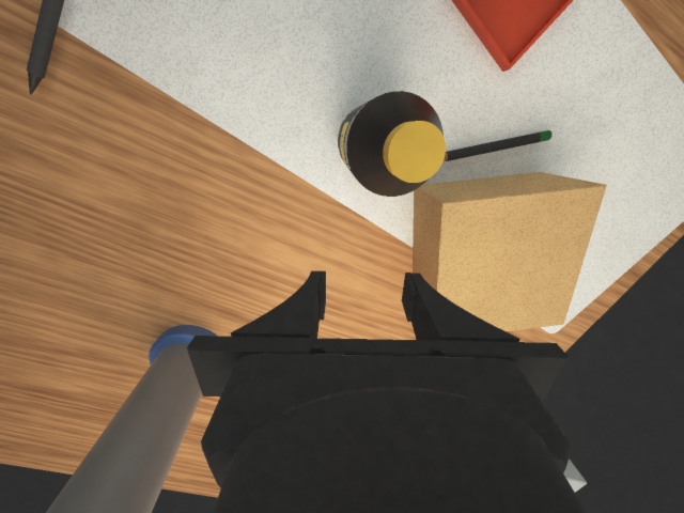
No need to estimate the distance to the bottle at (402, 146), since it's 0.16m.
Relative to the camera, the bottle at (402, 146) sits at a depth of 0.16m.
